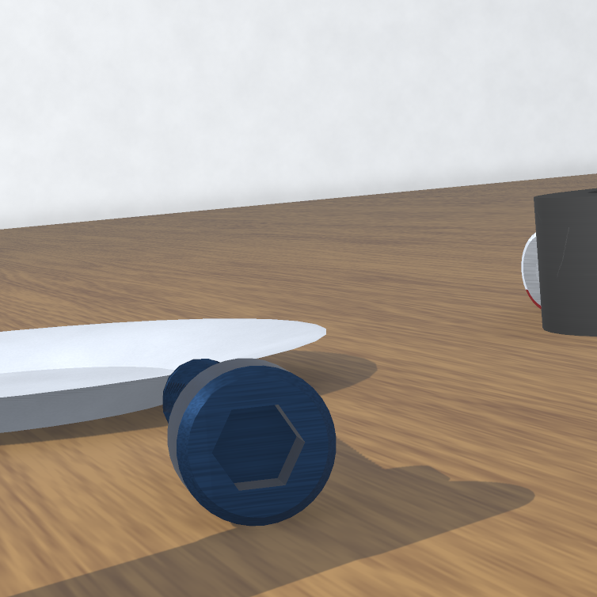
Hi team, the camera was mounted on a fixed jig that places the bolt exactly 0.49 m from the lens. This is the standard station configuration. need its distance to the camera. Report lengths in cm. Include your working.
Depth = 49.0 cm (as stated)
There's nothing to calculate: the depth is 49.0 cm.
